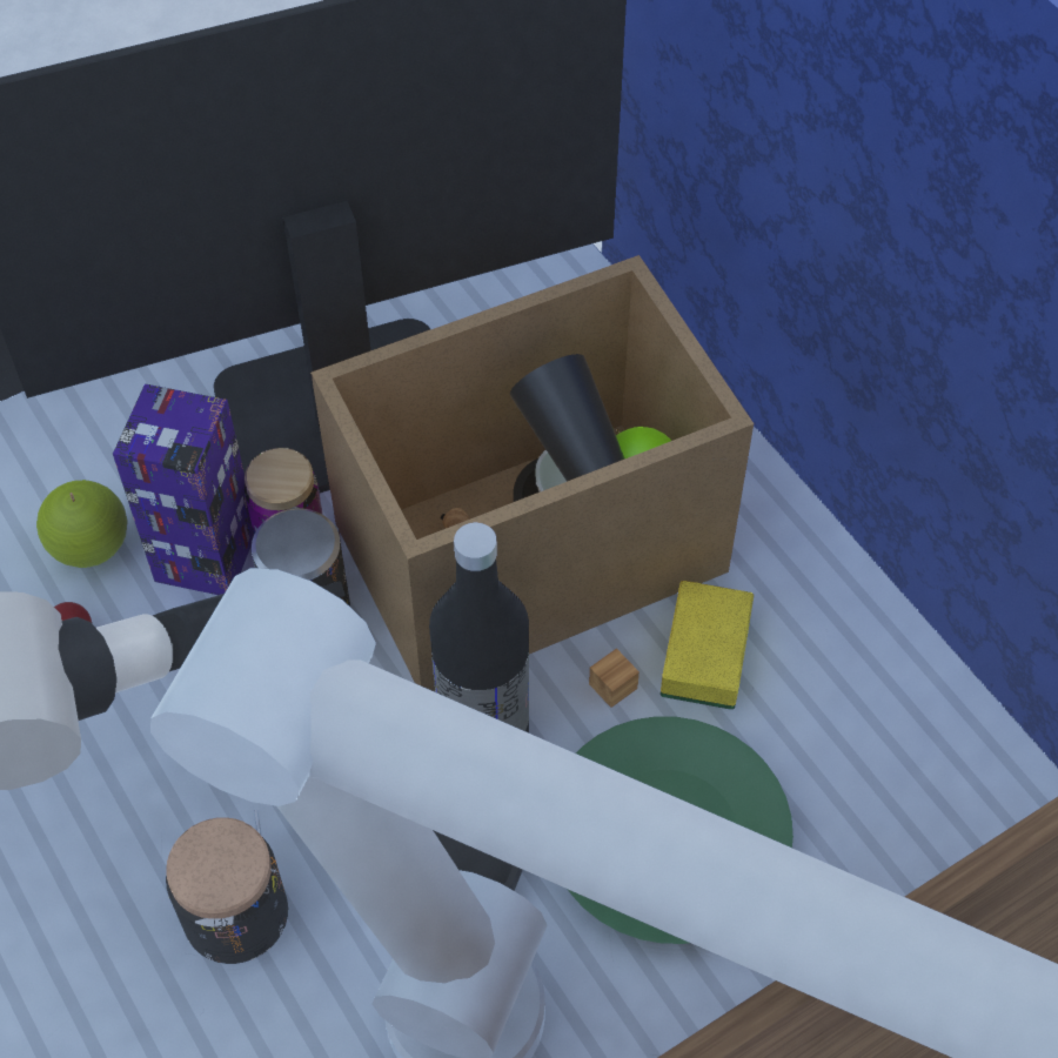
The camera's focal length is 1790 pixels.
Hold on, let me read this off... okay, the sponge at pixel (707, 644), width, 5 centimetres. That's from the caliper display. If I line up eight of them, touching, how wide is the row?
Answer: 40 centimetres
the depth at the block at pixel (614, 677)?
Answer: around 118 centimetres
